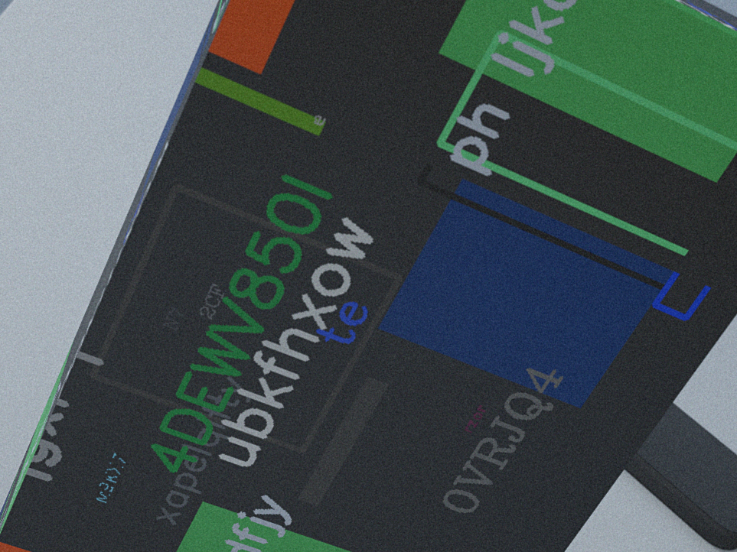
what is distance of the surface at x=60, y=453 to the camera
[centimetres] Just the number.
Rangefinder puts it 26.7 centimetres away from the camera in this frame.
26.7
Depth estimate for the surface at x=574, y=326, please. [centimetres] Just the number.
26
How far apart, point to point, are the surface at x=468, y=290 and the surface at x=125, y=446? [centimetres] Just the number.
9.3
